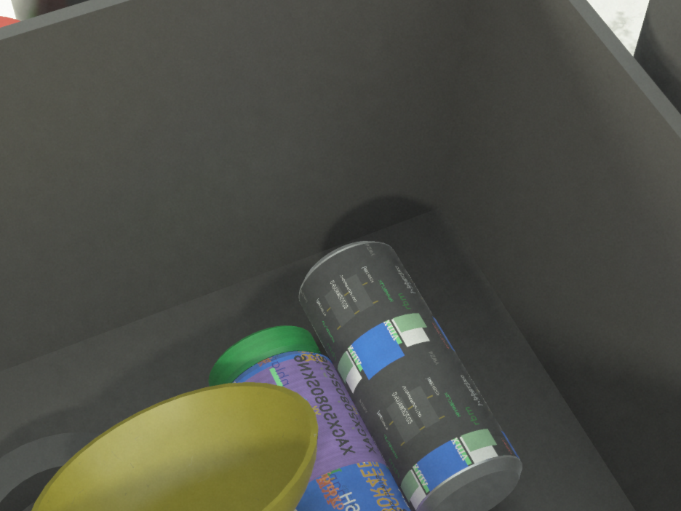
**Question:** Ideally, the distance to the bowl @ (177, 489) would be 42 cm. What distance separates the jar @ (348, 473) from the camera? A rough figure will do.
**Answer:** The jar @ (348, 473) sits about 55 cm away.

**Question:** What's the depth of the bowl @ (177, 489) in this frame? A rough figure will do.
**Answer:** The depth is 55 cm.

